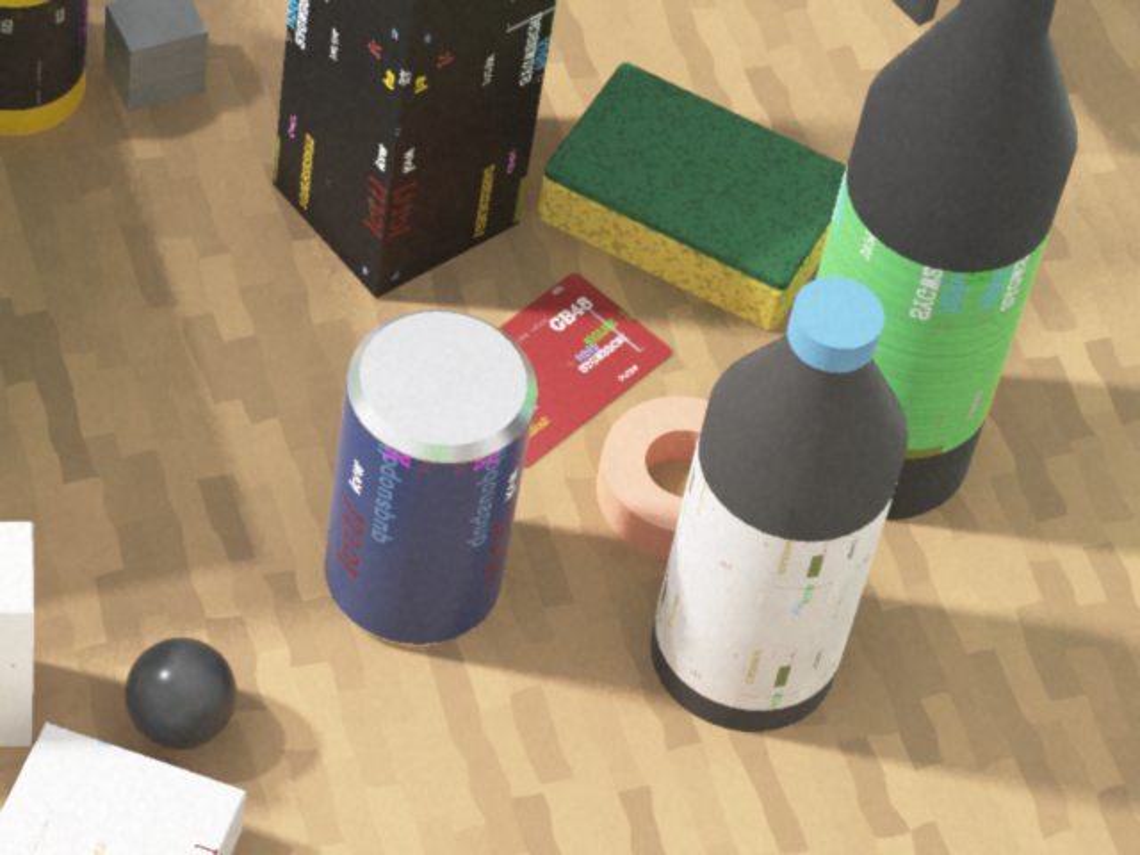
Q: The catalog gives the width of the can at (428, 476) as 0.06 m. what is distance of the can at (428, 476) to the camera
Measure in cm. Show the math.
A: Actual span ≈ 6.0 cm (from the question)
Opposite edges: (338, 463), (517, 492)
Span in the image = √((517 − 338)² + (492 − 463)²) = 181 px
Focal length ≈ 3890 px
Distance from the camera = focal length × actual span ÷ span in the image = 3890 × 6.0 ÷ 181 = 129.0 cm
